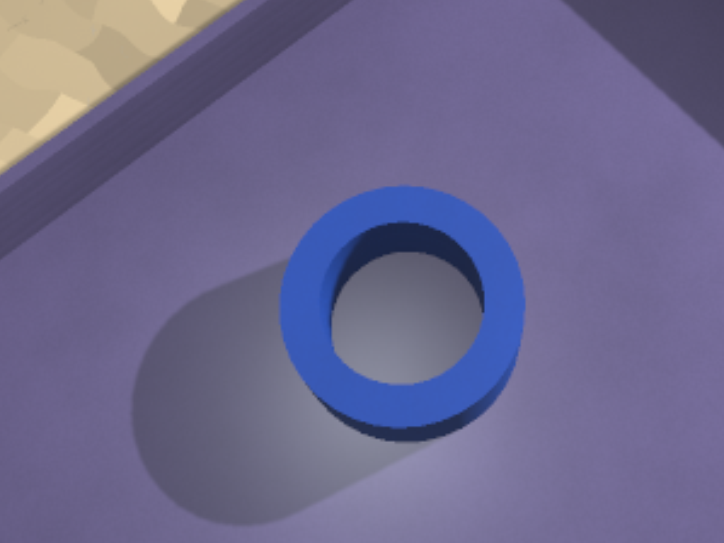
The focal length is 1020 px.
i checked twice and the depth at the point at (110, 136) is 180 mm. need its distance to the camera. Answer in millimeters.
180 mm.
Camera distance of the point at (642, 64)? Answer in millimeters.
187 mm.
